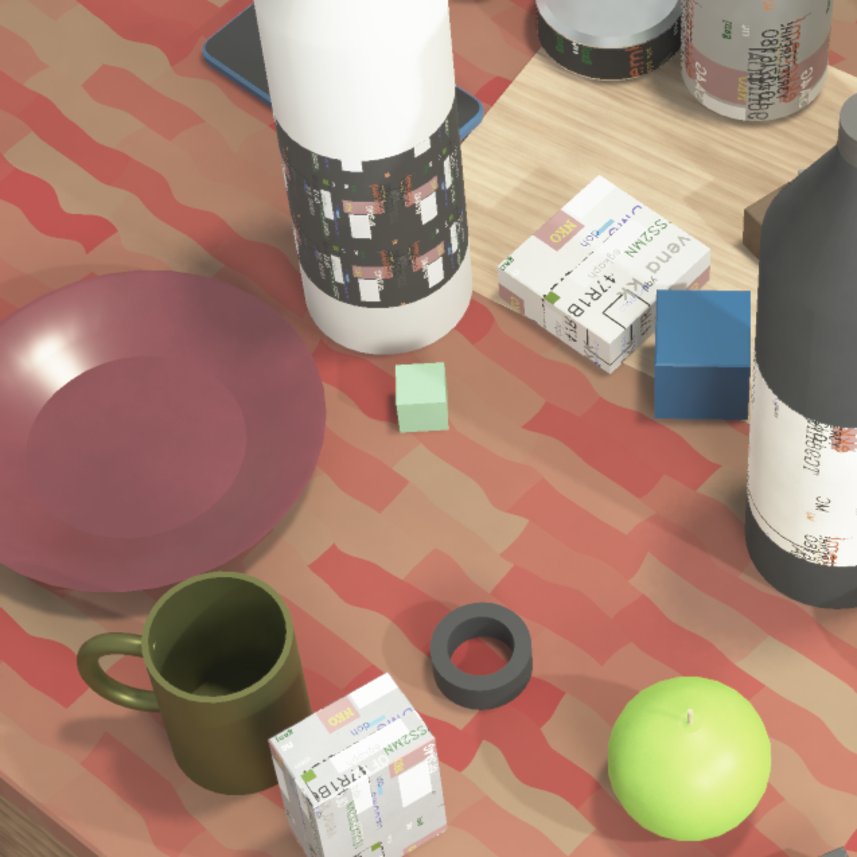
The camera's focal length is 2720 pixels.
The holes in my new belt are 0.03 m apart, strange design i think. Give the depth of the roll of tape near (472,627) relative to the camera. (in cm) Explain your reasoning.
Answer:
Actual span ≈ 4.8 cm
Opposite edges: (431, 656), (532, 656)
Span in pixels = 532 − 431 = 101 px
Distance from the camera = focal length × actual span / span in pixels = 2720 × 4.8 / 101 = 129.3 cm
